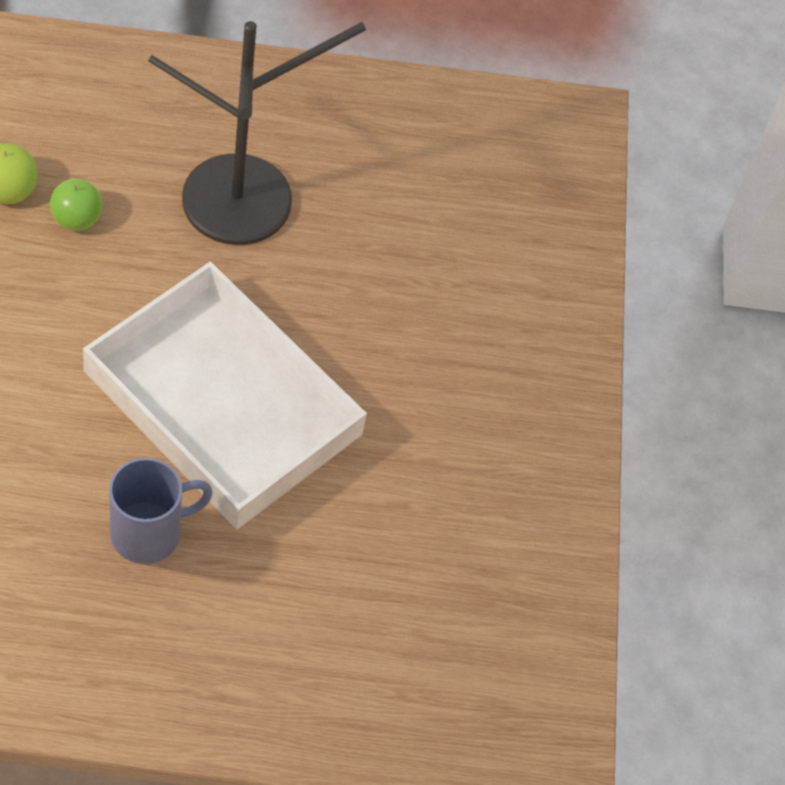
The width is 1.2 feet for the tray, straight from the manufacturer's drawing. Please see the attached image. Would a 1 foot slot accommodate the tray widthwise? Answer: Nope.
